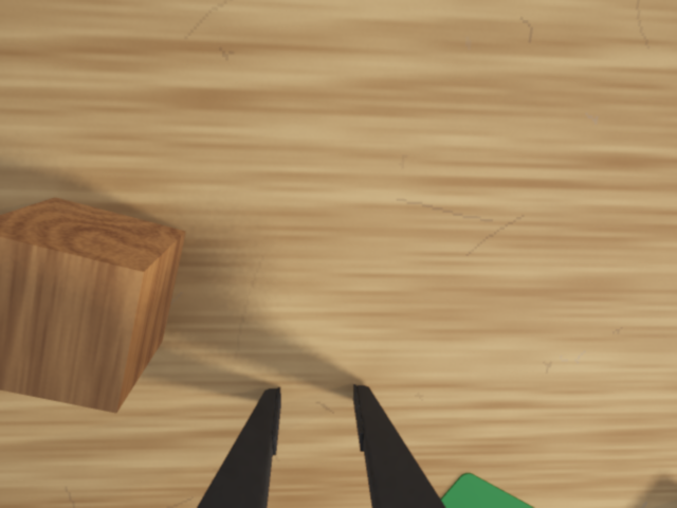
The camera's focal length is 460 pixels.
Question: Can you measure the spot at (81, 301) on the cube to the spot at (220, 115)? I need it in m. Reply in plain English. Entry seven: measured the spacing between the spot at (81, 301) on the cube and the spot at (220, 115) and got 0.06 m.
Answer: 0.06 m

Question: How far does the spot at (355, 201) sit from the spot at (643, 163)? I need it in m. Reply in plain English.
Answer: I get 0.09 m.

